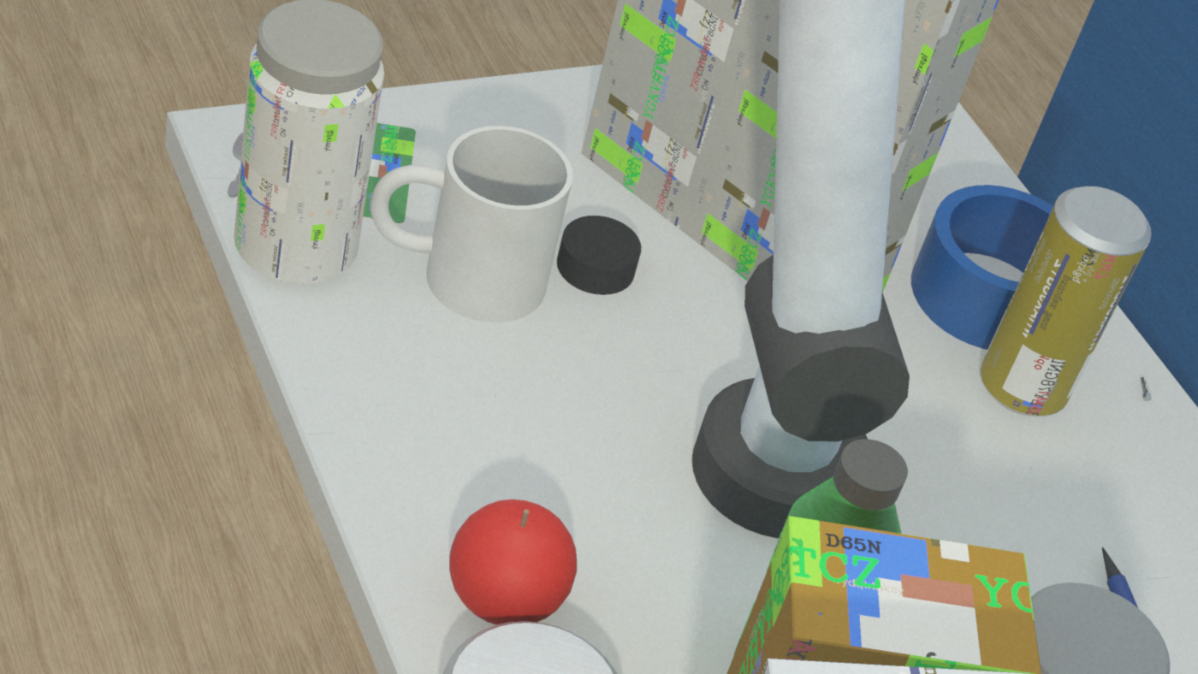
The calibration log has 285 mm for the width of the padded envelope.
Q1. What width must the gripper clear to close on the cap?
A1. My estimate is 45 mm.

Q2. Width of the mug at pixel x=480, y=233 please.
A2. I'd say 103 mm.

